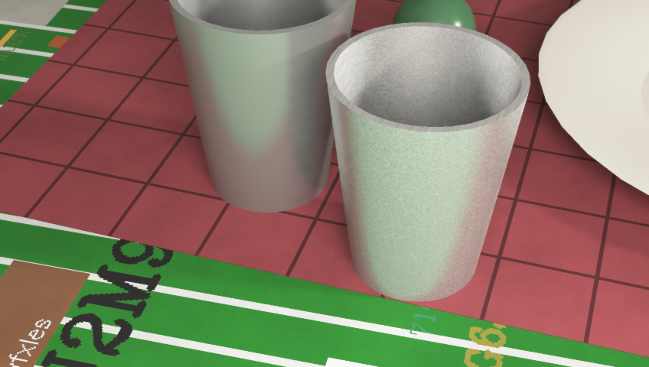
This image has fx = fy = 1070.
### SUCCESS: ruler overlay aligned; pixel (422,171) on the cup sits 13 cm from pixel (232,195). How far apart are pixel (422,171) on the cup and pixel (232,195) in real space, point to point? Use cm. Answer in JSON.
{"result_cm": 13}

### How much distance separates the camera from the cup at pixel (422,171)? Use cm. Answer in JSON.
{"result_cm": 40}

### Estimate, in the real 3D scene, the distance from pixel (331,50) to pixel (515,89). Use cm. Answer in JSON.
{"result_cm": 8}

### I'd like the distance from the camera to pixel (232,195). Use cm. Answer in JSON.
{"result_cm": 51}

